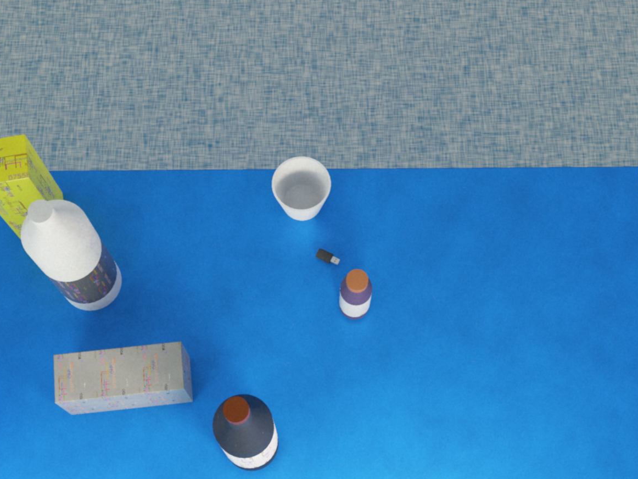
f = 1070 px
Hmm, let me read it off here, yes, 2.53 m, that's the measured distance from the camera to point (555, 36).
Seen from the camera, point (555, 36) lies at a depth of 2.53 m.
